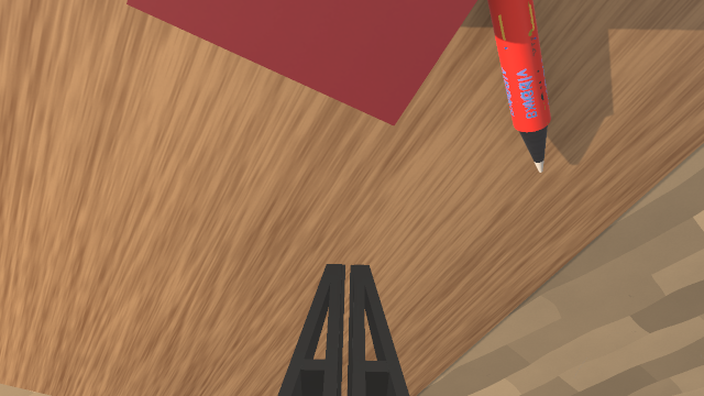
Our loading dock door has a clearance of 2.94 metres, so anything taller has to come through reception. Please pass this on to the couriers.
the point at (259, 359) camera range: 0.28 metres
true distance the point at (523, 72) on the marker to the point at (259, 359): 0.2 metres
